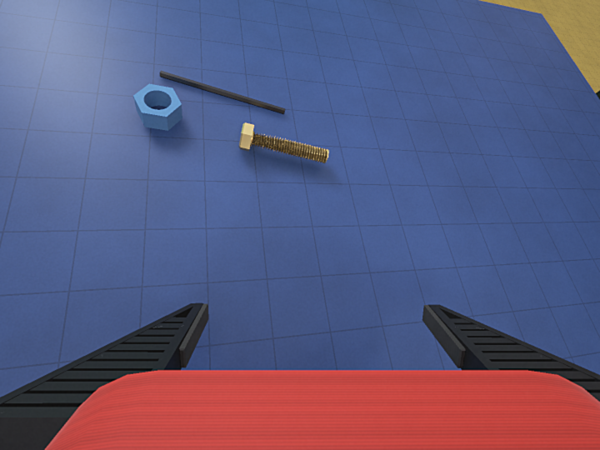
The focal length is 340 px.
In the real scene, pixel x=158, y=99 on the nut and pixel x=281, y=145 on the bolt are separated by 6.7 cm, point to point.
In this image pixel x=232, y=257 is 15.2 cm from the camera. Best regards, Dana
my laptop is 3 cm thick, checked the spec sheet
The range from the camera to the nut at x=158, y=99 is 17.5 cm.
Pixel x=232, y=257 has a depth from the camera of 15.2 cm.
